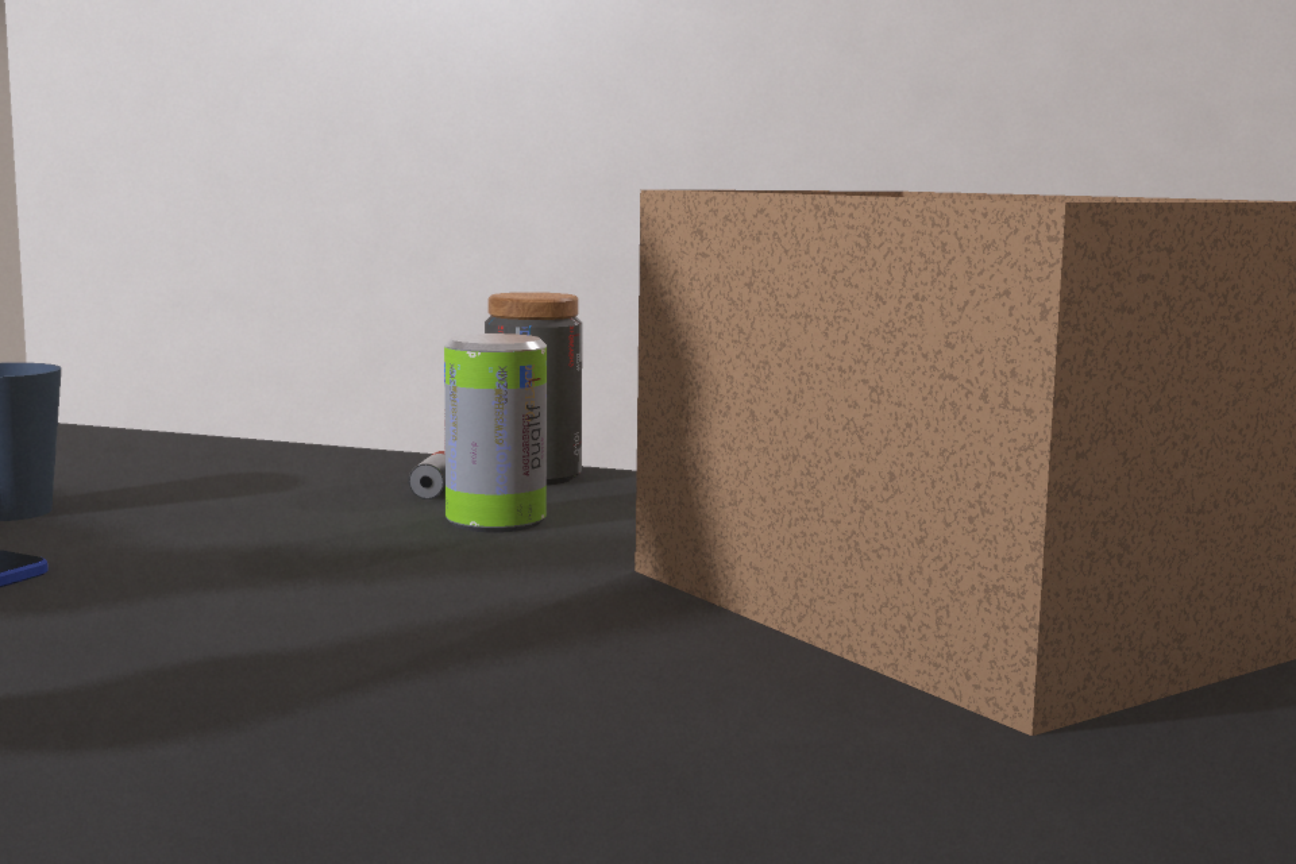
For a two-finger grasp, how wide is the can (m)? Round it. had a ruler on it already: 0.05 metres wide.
0.05 metres

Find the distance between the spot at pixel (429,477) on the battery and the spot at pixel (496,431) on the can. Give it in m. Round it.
0.1 metres

